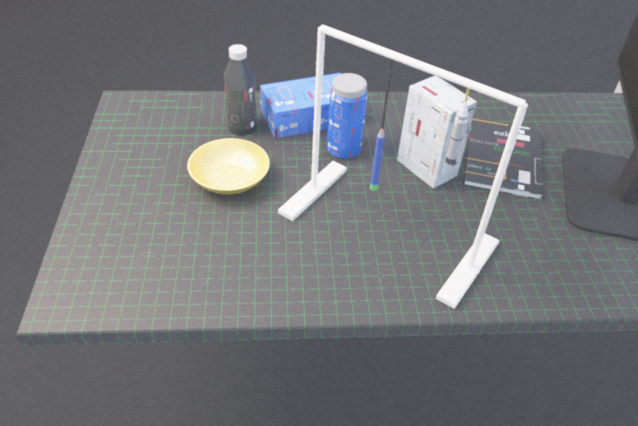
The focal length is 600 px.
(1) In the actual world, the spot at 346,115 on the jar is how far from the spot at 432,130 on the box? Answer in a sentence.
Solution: Between the spot at 346,115 on the jar and the spot at 432,130 on the box, the distance is 5.8 inches.
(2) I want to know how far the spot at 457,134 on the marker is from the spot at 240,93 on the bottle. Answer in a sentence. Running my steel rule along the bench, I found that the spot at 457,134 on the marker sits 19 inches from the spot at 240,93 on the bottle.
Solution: A straight line from the spot at 457,134 on the marker to the spot at 240,93 on the bottle would be 19 inches long.
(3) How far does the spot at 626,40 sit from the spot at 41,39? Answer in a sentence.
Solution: As the crow flies, the spot at 41,39 to the spot at 626,40 is 106.6 inches.
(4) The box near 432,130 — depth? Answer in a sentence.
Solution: The box near 432,130 has a depth from the camera of 42.1 inches.
